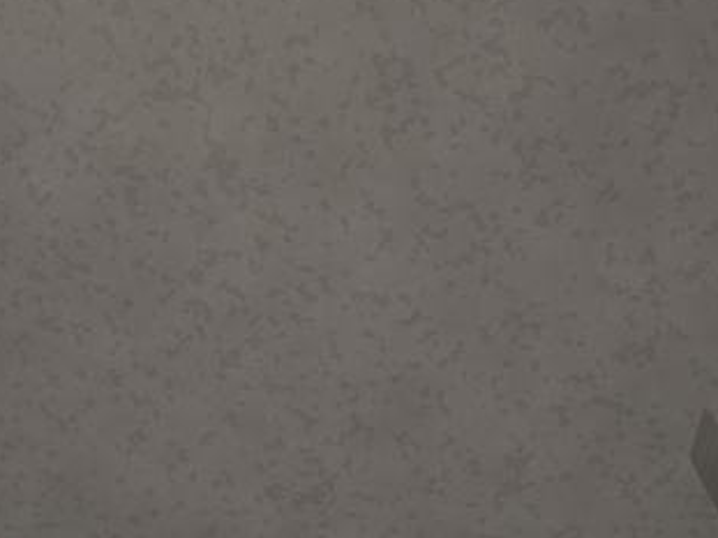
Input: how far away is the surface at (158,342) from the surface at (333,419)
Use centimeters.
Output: 10.9 centimetres
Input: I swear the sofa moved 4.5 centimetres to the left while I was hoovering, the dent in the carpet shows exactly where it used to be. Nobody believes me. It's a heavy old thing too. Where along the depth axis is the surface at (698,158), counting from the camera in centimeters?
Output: 41 centimetres
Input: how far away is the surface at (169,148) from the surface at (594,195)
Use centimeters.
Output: 23 centimetres
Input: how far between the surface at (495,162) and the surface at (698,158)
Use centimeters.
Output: 10.5 centimetres
